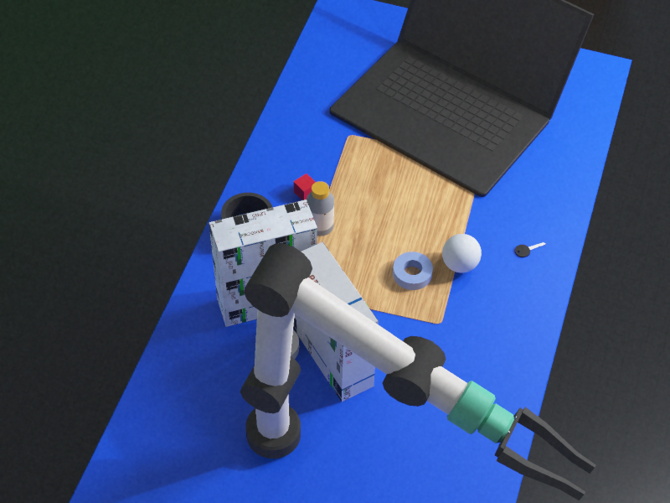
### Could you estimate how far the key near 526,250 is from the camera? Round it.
7 feet

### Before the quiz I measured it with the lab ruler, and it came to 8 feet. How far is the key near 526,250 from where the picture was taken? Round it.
8 feet

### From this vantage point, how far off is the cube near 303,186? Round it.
8 feet

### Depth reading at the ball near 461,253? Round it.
8 feet

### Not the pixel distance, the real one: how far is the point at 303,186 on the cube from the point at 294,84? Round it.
1 foot

